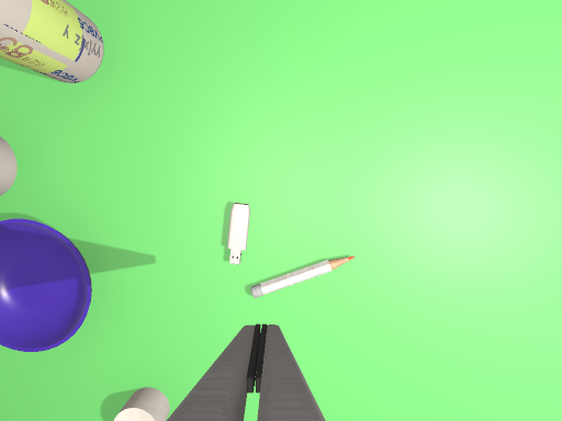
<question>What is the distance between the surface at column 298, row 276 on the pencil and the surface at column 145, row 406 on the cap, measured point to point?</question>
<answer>Approximately 159 mm.</answer>
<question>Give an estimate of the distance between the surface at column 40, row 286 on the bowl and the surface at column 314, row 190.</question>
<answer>About 241 mm apart.</answer>
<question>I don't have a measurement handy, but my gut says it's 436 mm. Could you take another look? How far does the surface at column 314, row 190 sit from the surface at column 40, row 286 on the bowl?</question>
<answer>Approximately 241 mm.</answer>
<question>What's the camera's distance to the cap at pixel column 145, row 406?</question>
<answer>It's about 264 mm away.</answer>
